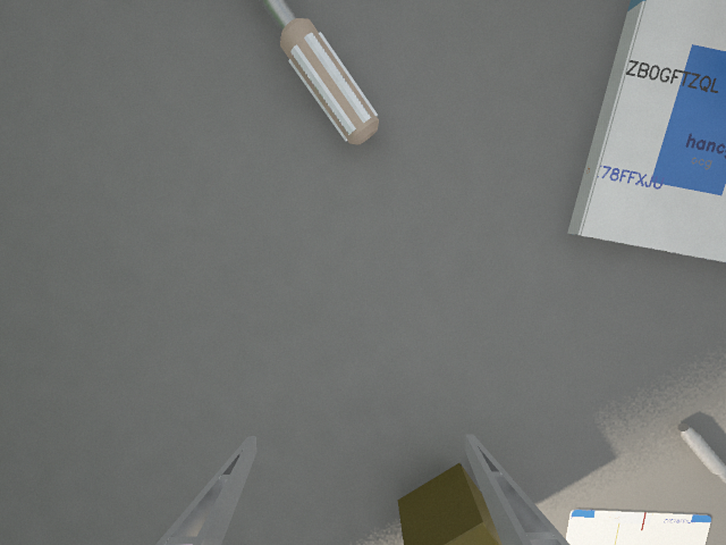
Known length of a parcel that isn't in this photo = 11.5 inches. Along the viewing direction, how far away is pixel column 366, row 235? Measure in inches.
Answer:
7.8
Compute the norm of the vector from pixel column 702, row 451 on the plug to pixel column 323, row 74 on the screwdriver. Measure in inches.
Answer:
11.2
